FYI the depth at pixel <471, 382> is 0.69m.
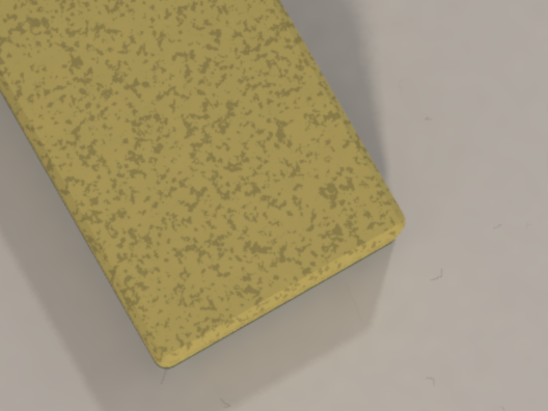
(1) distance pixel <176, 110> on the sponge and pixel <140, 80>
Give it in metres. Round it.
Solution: Roughly 0.01m
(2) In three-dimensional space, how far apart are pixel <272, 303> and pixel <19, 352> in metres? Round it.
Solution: Roughly 0.06m
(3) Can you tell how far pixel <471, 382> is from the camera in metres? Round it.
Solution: 0.69m
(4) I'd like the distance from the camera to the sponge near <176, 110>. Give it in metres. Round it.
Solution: Roughly 0.67m
